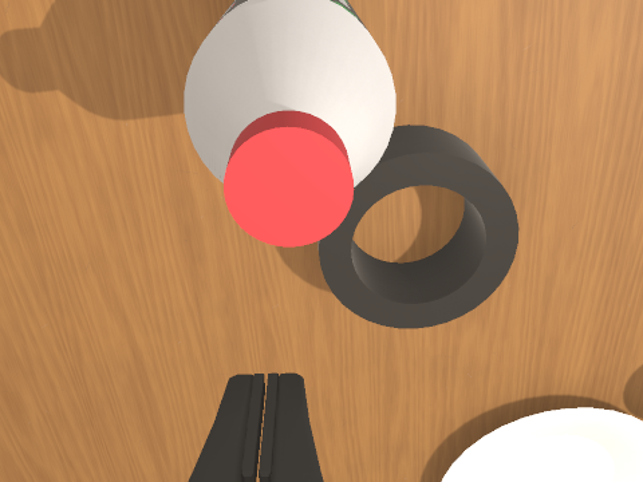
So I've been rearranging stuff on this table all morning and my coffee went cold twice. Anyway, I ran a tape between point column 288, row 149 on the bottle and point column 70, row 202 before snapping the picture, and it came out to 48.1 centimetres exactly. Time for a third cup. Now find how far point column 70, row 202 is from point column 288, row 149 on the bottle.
48.1 centimetres.

